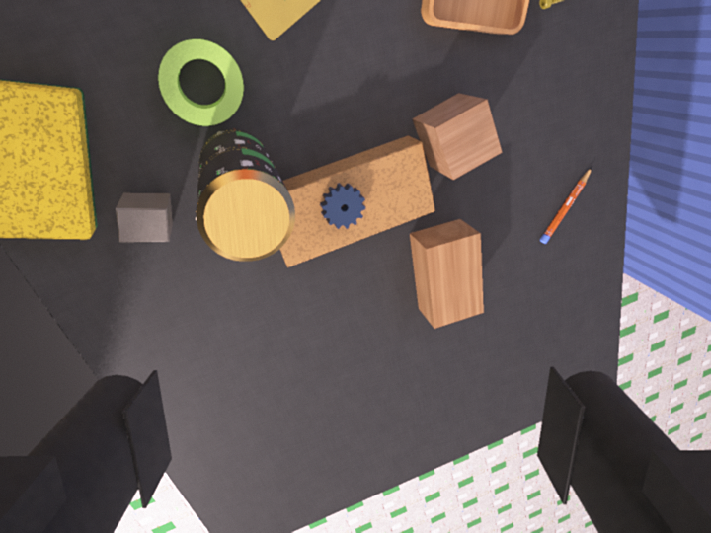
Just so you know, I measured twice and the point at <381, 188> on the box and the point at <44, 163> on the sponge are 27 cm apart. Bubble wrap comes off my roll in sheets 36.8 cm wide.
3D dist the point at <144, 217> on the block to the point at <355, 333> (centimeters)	26.3
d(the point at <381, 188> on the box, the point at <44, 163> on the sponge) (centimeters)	27
